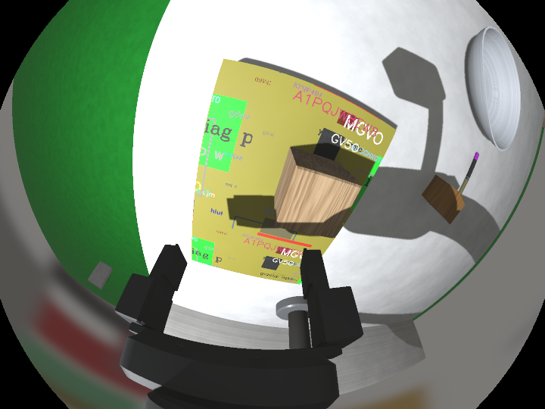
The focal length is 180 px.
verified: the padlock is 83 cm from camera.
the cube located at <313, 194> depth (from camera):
11 cm
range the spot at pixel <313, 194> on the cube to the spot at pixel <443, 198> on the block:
19.3 cm
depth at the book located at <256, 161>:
14.7 cm
